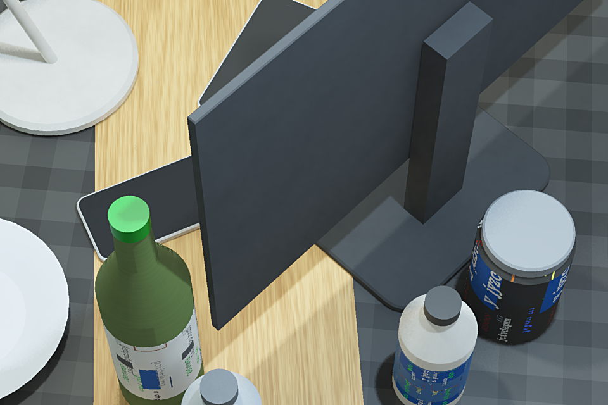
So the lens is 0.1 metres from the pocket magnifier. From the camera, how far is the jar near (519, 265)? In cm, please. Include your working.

True span ≈ 8.2 cm
Opposite edges: (472, 250), (565, 281)
Span in pixels = sqrt((565 - 472)^2 + (281 - 250)^2) = 98 px
Focal length ≈ 1530 px
Distance from the camera = focal length * true span / span in pixels = 1530 * 8.2 / 98 = 128.0 cm
